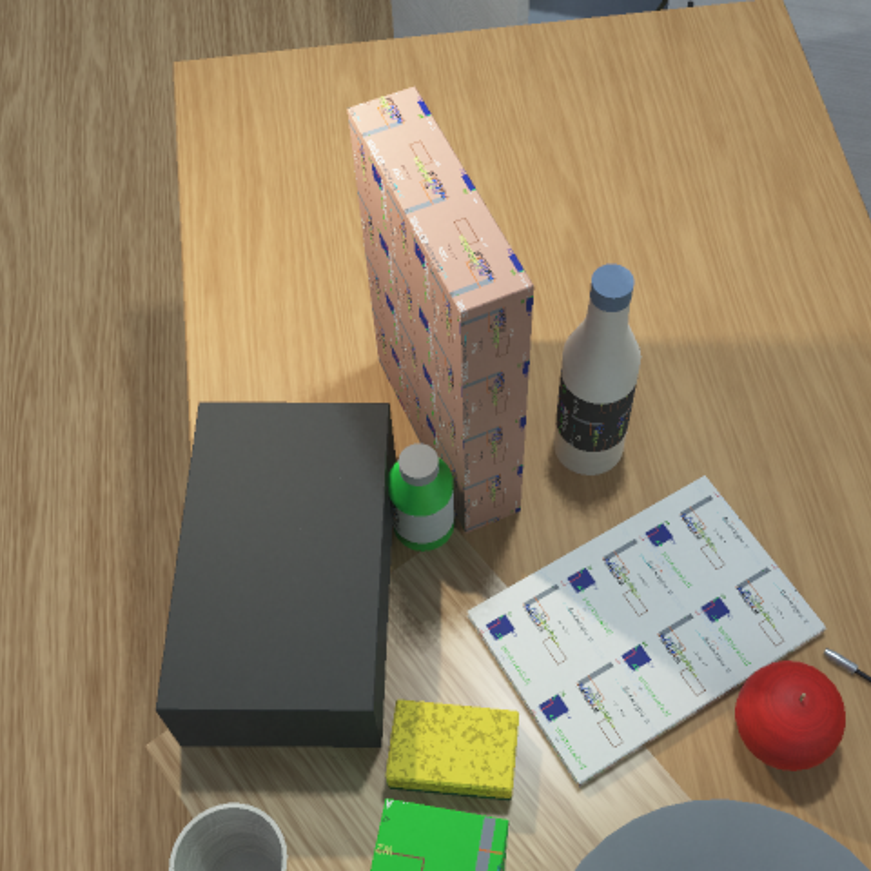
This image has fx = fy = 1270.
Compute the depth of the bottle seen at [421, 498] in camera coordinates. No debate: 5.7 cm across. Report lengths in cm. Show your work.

Actual span ≈ 5.7 cm, as given
Edges: (391, 497), (452, 497)
Span in pixels = 452 − 391 = 61 px
Depth = focal length × actual span / span in pixels = 1270 × 5.7 / 61 = 118.7 cm
